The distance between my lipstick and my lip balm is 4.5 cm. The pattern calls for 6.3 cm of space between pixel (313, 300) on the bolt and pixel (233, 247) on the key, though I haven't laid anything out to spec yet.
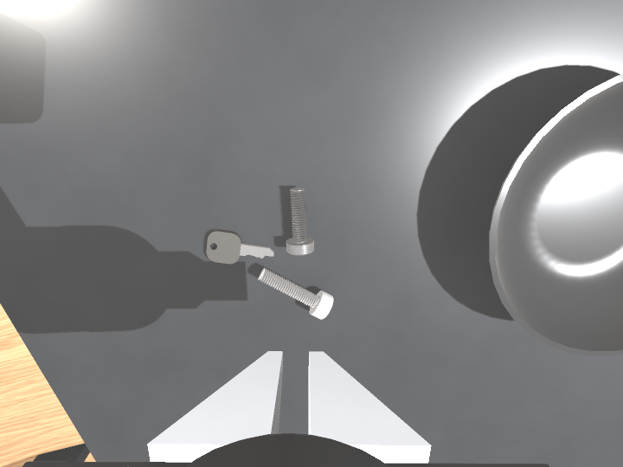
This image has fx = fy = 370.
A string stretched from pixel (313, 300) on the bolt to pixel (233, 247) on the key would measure 5.4 cm.
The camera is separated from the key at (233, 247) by 20.6 cm.
